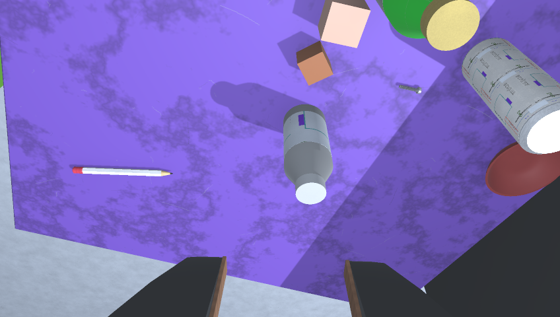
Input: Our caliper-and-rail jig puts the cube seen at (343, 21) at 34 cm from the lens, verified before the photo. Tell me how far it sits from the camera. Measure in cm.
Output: 34
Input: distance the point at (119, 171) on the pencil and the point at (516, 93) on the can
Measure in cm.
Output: 46.5
